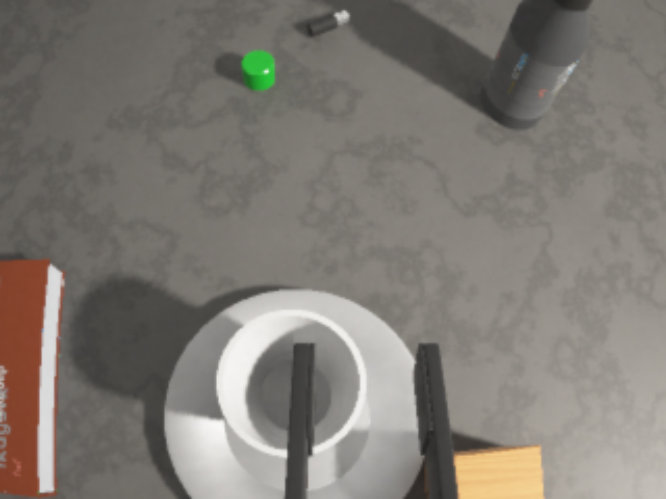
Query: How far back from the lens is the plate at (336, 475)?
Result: The depth is 312 millimeters.
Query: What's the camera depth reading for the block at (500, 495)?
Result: Roughly 263 millimeters from the viewpoint.
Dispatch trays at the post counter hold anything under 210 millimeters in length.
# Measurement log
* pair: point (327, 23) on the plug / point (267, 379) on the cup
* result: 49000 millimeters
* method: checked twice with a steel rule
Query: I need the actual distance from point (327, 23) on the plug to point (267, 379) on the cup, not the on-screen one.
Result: 49000 millimeters can't be right. It looks like about 281 millimeters.
